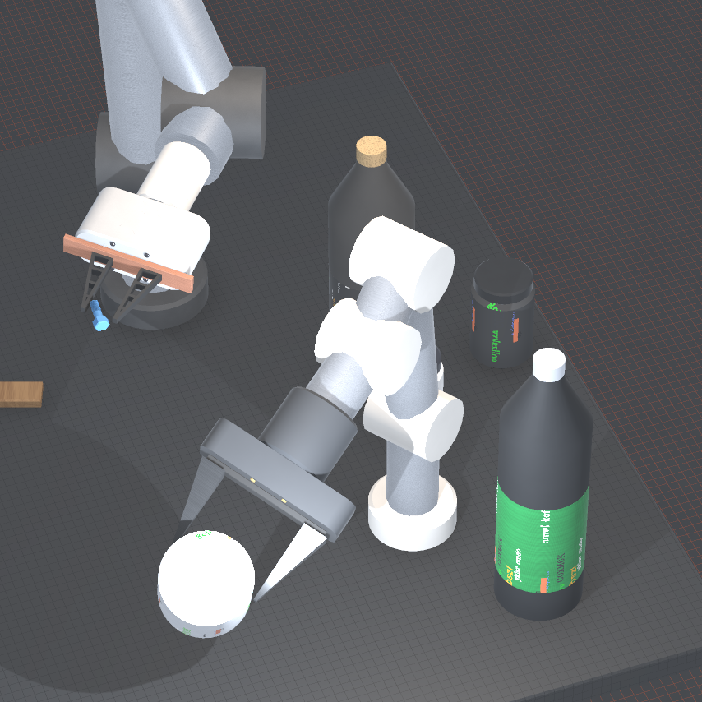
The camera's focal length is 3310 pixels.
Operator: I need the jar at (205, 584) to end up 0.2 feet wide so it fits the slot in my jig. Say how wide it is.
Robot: 0.3 feet
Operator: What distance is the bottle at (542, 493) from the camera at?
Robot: 10.2 feet
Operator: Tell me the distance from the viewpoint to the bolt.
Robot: 9.9 feet
